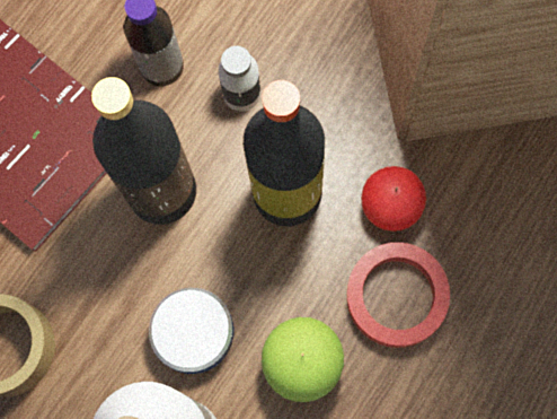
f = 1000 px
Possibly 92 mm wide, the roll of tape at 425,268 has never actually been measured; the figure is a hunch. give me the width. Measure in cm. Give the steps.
Distance from the camera ≈ 104.1 cm
Endpoints: (361, 258), (433, 331)
Size in the image = sqrt((433 - 361)^2 + (331 - 258)^2) = 103 px
Actual size = distance from the camera * size in the image / focal length = 104.1 * 103 / 1000 = 10.7 cm
